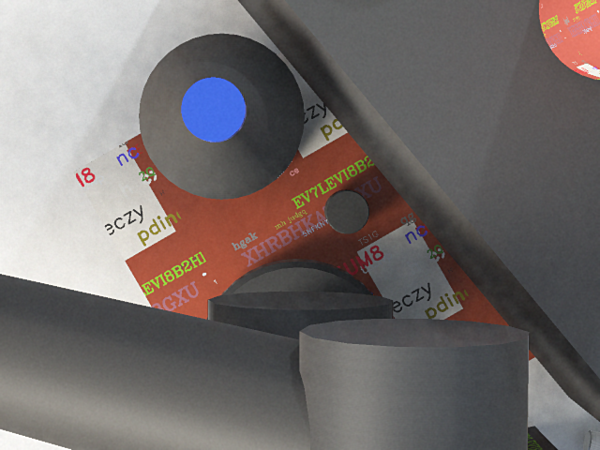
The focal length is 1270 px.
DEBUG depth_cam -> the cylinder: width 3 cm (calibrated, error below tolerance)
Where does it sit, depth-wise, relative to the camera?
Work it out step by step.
Real size ~ 3.0 cm, as given
Opposite edges: (326, 201), (367, 221)
Apparent size = sqrt((367 - 326)**2 + (221 - 201)**2) = 46 px
Depth = focal length * real size / apparent size = 1270 * 3.0 / 46 = 82.8 cm
